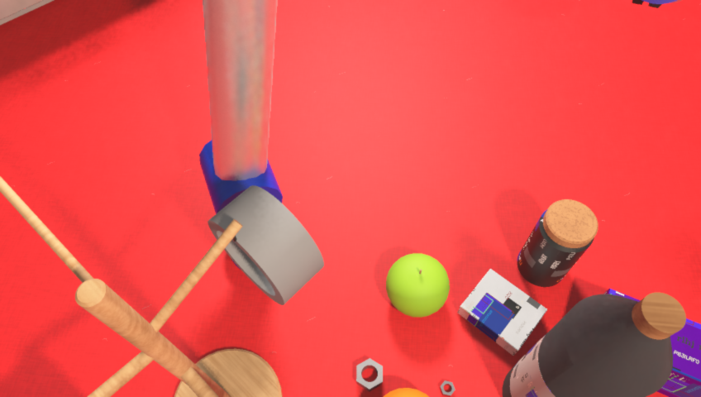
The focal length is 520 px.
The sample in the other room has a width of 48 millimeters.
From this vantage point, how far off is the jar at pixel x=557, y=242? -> It's roughly 608 millimeters from the lens.
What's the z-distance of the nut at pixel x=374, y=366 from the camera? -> Depth: 643 millimeters.
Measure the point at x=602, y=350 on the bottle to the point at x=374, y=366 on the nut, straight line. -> Somewhere around 304 millimeters.
